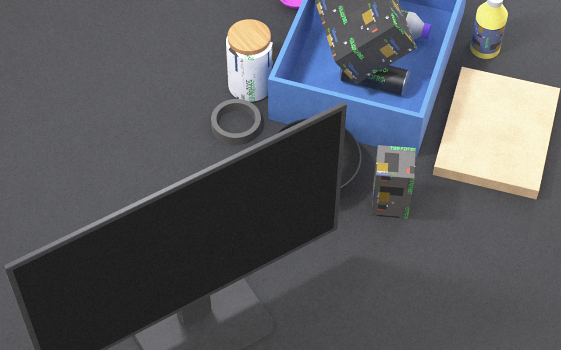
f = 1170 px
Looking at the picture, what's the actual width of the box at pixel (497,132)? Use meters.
0.2 m
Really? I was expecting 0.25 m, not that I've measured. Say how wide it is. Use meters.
0.2 m
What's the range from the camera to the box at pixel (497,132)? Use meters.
2.23 m
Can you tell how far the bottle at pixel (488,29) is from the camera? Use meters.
2.31 m
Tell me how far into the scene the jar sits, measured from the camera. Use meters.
2.21 m
